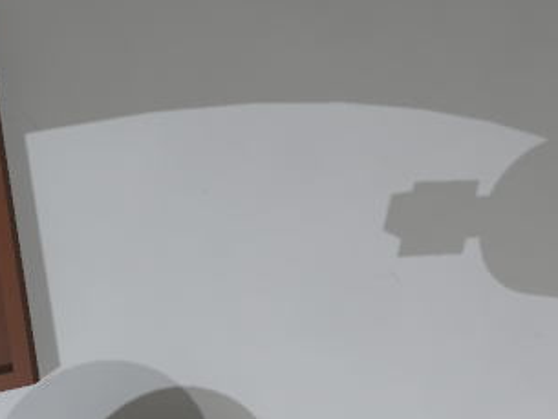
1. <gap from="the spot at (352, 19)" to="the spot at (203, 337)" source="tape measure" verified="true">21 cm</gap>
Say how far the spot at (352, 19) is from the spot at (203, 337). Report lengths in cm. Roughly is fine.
21
